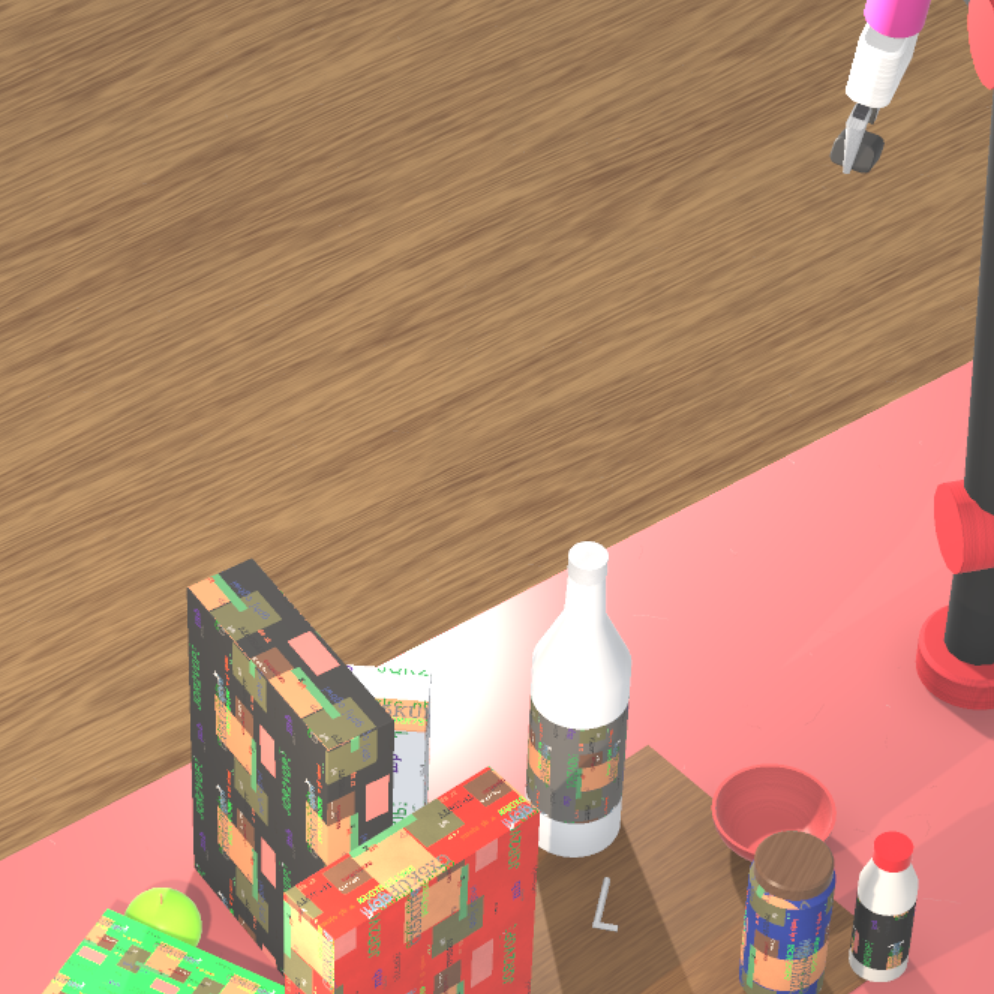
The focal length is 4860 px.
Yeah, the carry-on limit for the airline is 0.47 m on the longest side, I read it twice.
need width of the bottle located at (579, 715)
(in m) 0.07 m
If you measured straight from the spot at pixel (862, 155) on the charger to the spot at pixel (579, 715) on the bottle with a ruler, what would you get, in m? 0.61 m
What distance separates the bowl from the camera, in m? 3.85 m
